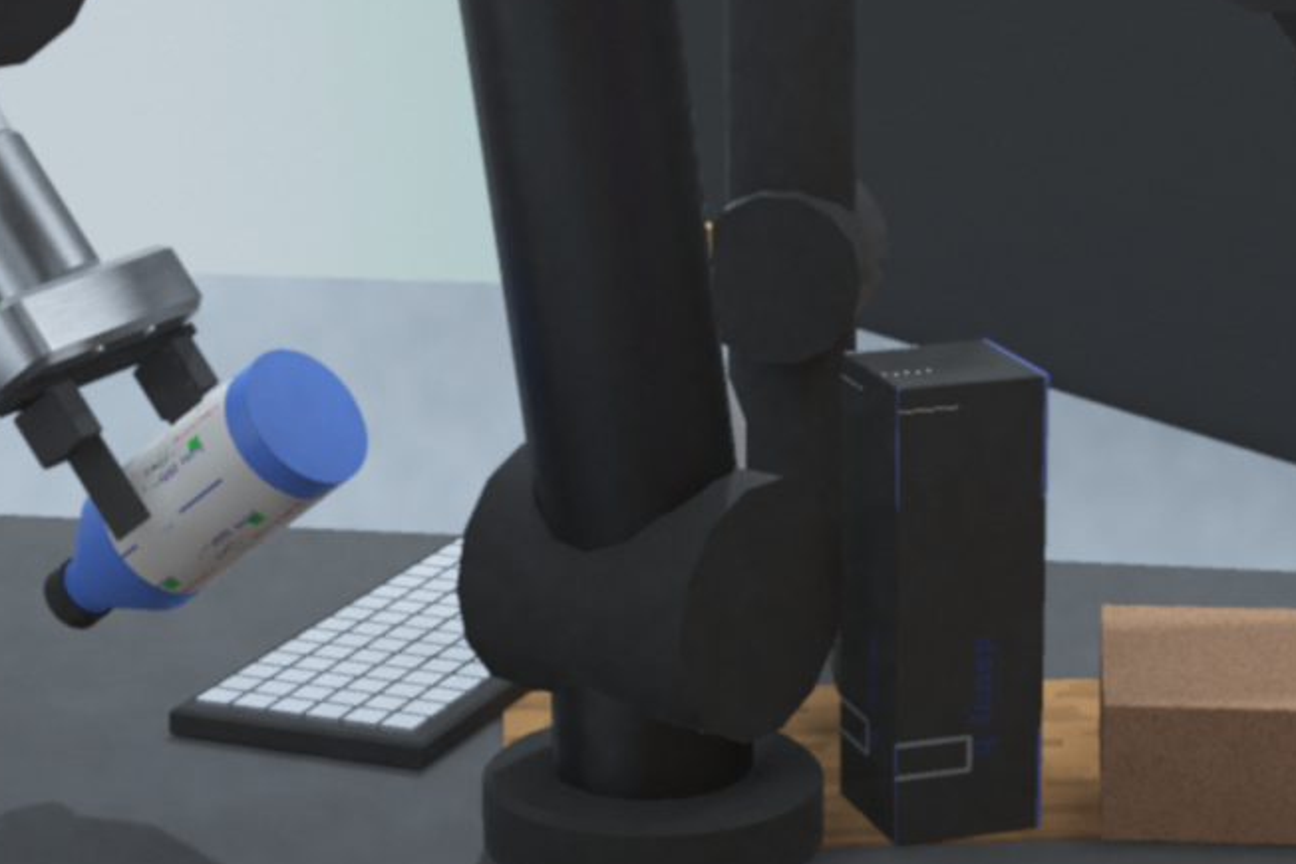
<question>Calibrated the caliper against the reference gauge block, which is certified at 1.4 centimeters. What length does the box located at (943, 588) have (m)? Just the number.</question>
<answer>0.21</answer>
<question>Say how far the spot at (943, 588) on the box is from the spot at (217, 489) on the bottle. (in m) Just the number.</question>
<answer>0.3</answer>
